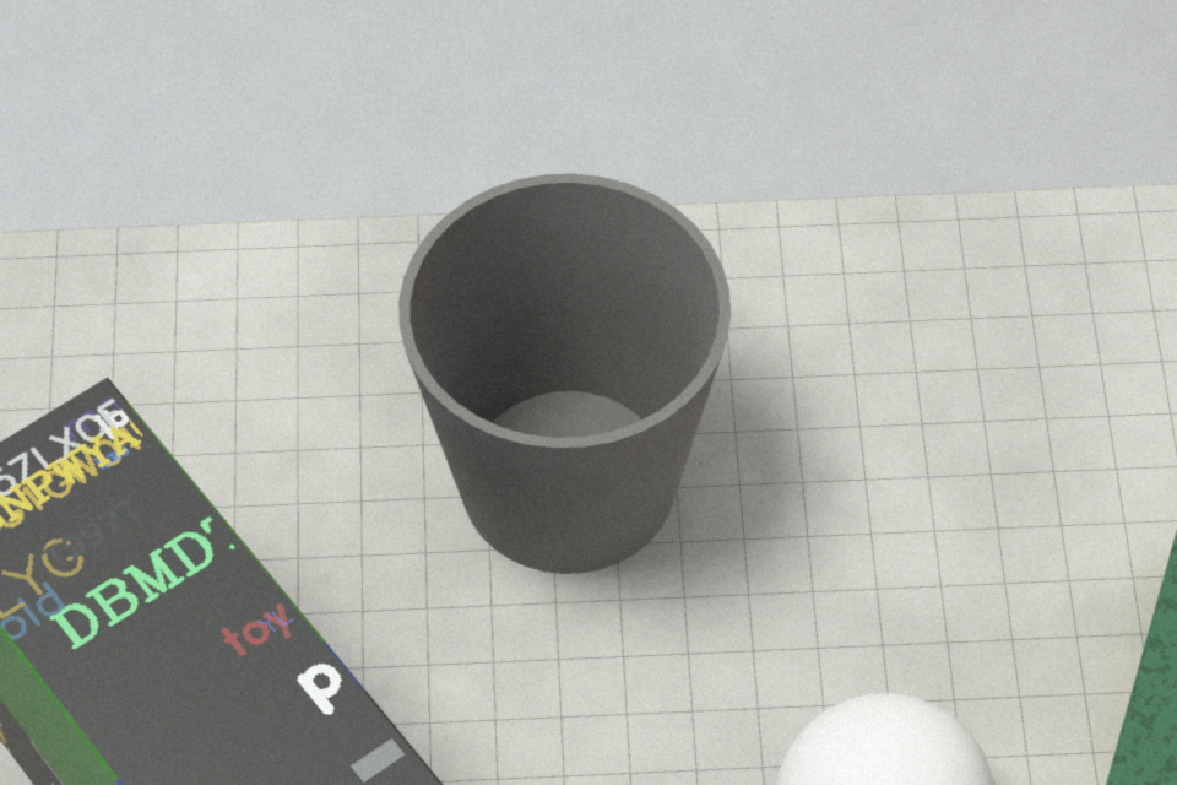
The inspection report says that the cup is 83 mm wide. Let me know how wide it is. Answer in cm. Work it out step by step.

Physical span ~ 8.3 cm (given)
No estimate is needed, so the answer is 8.3 cm.
